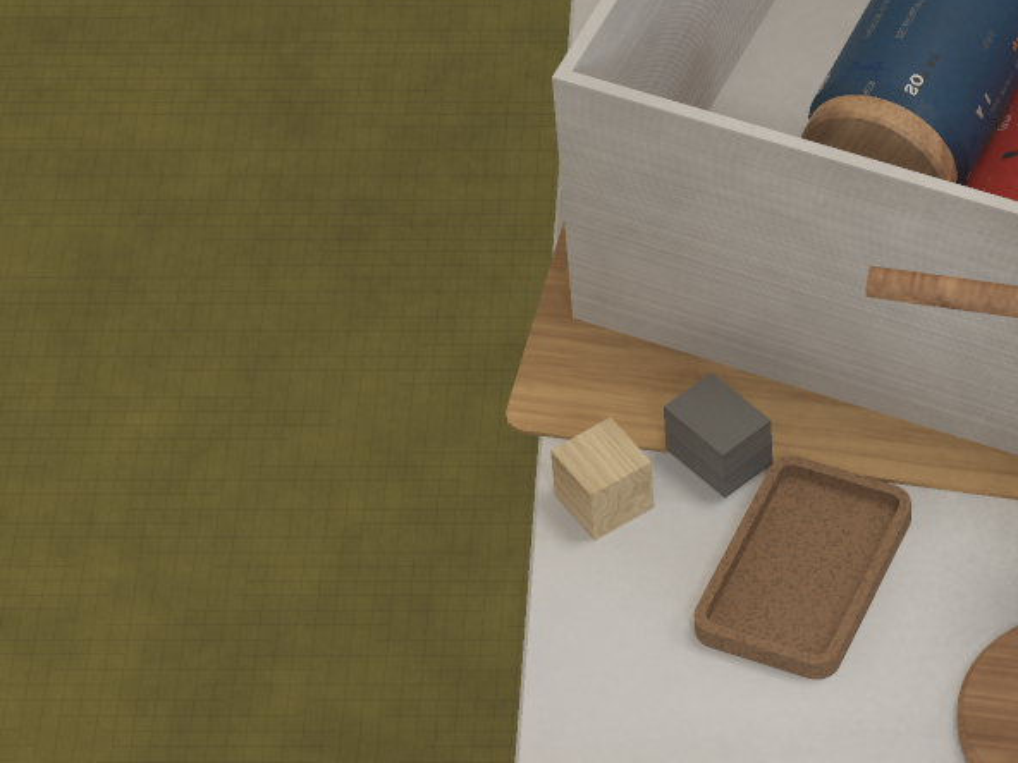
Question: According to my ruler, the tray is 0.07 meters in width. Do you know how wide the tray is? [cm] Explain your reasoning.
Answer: Actual span ≈ 7.0 cm (your figure)
So the width is 7.0 cm.
